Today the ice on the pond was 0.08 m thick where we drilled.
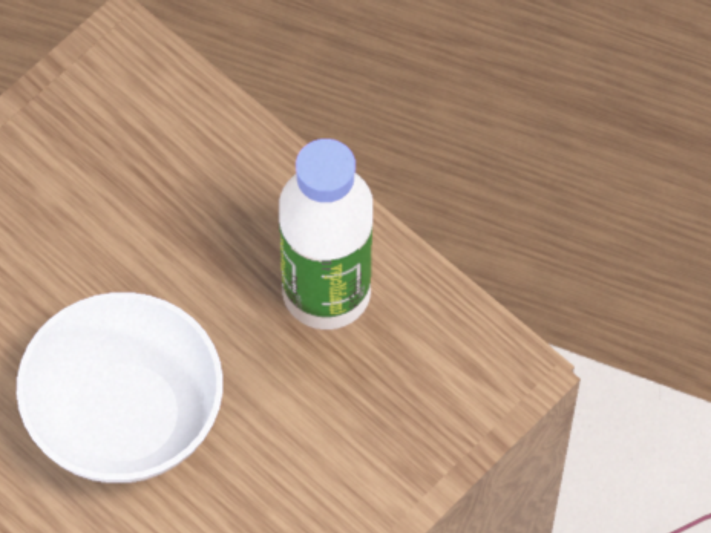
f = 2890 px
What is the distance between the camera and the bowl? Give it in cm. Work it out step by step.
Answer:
Physical size ~ 10.9 cm
Endpoints: (17, 387), (221, 387)
Apparent size = 221 - 17 = 204 px
Depth = focal length * physical size / apparent size = 2890 * 10.9 / 204 = 154.4 cm
